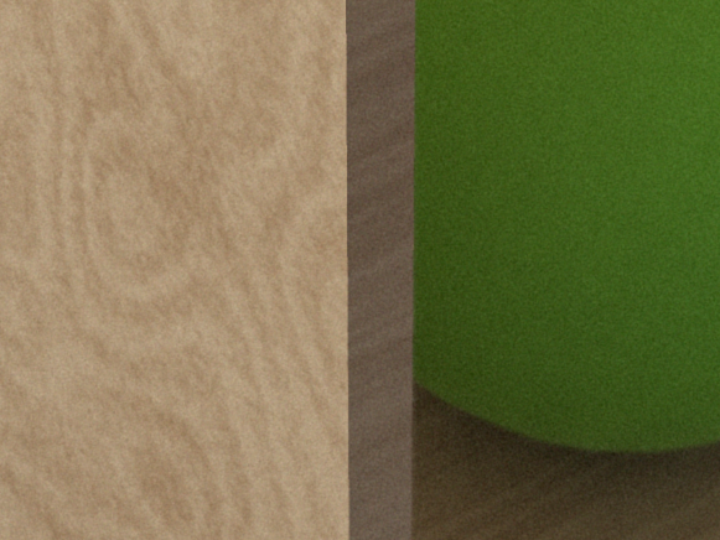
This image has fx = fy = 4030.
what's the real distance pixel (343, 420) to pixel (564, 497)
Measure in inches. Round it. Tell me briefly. Close to 5 inches.
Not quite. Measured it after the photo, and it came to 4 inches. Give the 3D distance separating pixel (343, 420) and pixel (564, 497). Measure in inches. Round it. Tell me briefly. You said it's 4 inches.
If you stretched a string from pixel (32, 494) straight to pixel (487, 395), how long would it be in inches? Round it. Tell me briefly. 2 inches
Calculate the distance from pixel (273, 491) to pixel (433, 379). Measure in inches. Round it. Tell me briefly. Straight line: 3 inches.
